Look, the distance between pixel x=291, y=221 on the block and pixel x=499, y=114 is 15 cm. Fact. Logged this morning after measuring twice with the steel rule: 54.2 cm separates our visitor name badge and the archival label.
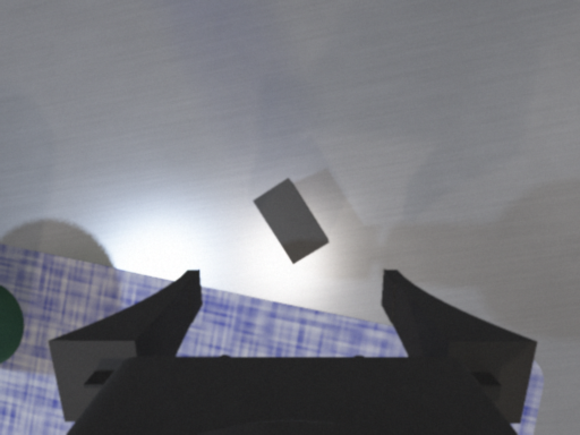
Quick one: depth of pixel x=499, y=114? 20.4 cm.
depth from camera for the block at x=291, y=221 The depth is 18.5 cm.
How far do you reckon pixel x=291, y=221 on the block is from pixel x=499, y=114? That's given as 15 cm.
